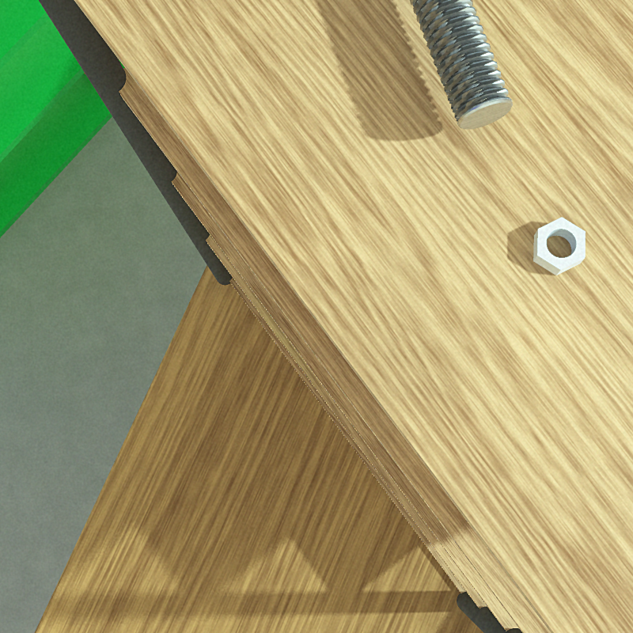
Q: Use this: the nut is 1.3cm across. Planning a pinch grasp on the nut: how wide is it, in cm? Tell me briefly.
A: The true width of the nut is 1.3 centimeters.
